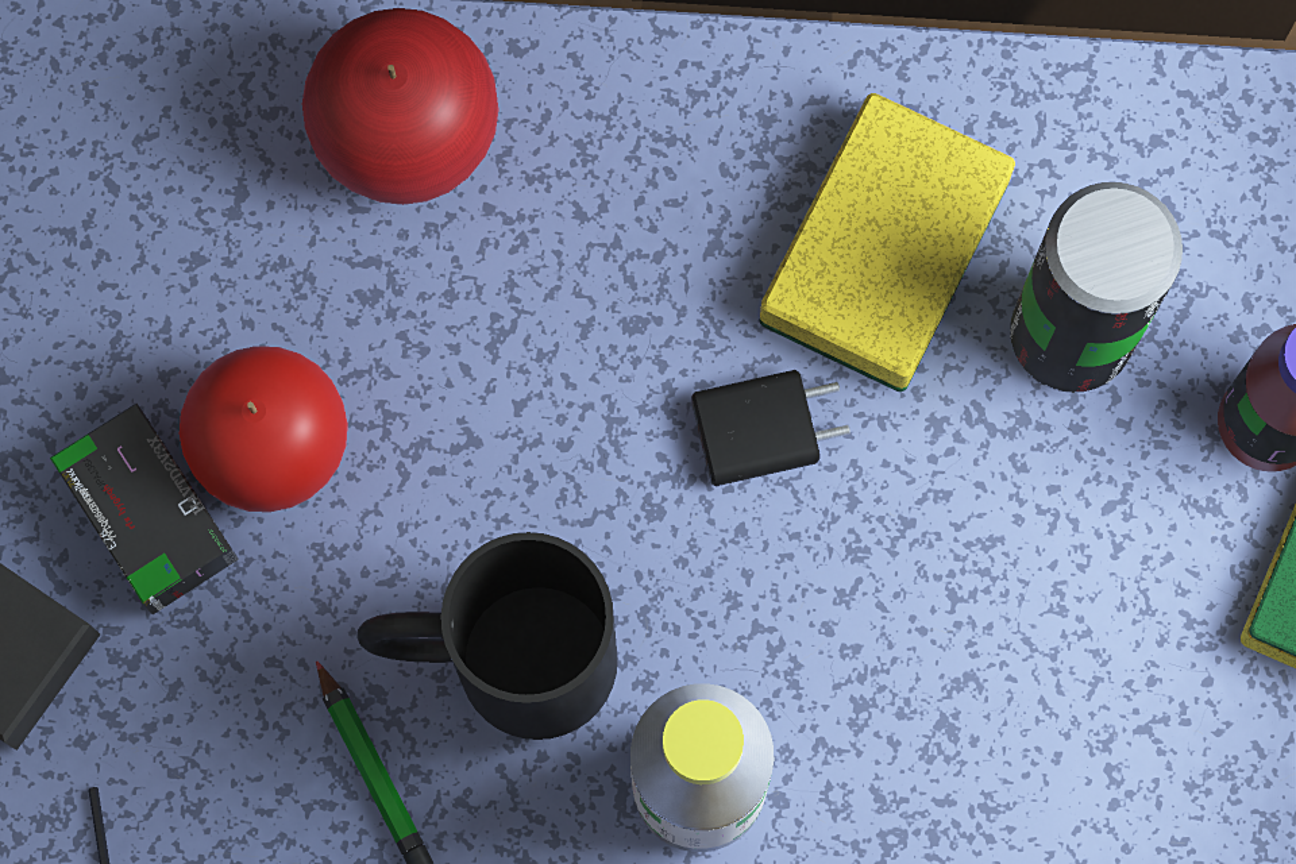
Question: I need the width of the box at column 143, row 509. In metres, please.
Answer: 0.043m

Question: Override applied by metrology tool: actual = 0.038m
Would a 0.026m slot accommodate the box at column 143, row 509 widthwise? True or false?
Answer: false

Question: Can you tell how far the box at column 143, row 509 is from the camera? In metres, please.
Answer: 1.145m

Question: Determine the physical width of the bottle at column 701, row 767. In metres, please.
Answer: 0.048m

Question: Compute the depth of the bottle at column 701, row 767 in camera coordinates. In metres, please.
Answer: 1.02m

